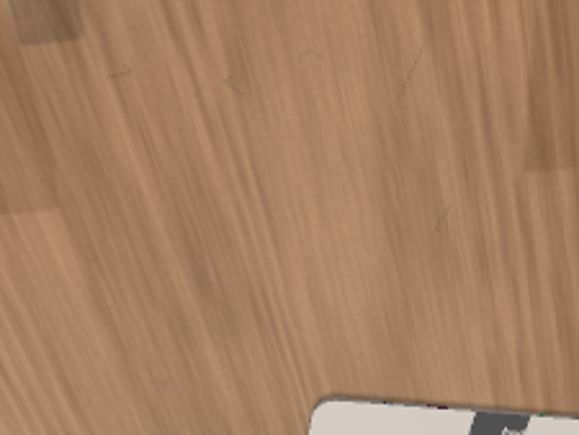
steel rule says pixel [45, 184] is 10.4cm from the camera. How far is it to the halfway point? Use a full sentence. Going by the figure you gave, it's 5.2cm.
